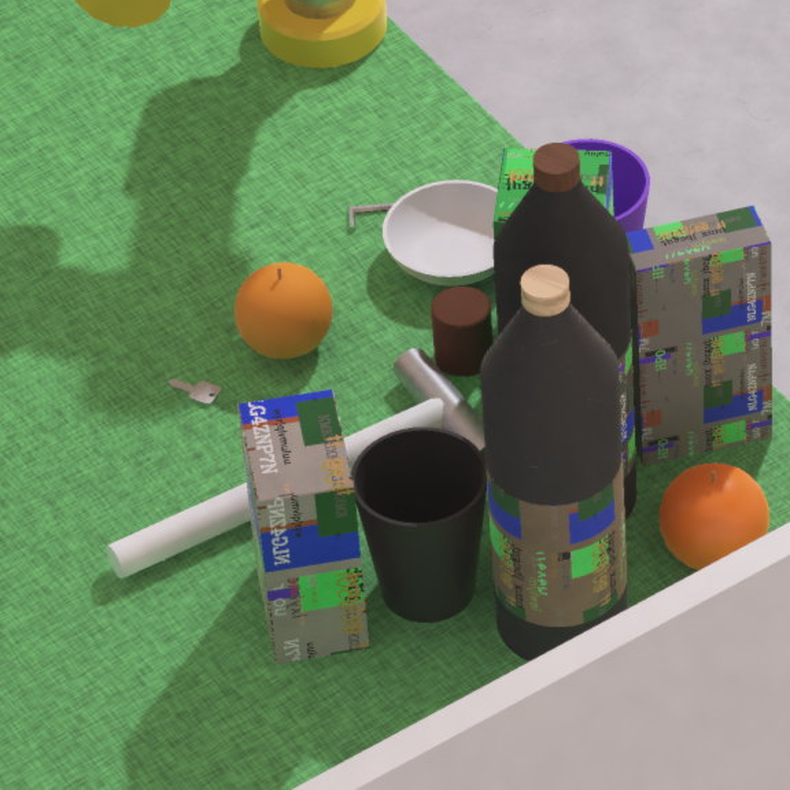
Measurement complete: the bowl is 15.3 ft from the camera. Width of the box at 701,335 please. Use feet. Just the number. 0.4
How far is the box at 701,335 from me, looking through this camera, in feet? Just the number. 14.2
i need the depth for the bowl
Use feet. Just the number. 15.3
